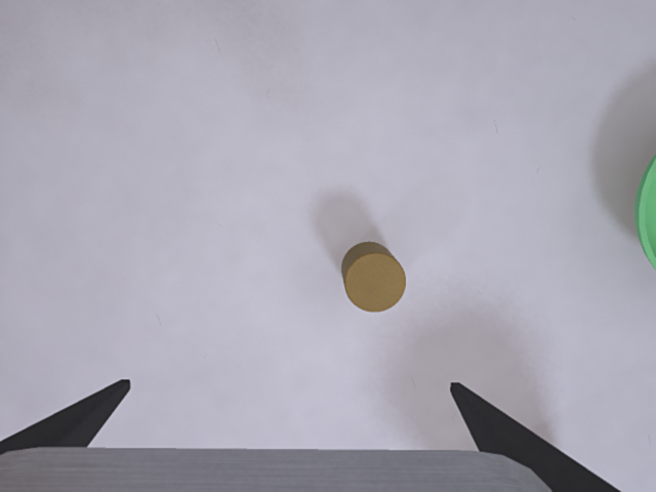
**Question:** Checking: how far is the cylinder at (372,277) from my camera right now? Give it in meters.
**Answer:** Roughly 0.217 meters from the viewpoint.

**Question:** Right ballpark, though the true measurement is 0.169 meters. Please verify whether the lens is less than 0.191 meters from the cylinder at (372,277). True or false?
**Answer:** True

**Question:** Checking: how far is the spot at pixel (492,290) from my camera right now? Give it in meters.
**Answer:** It's 0.197 meters away.

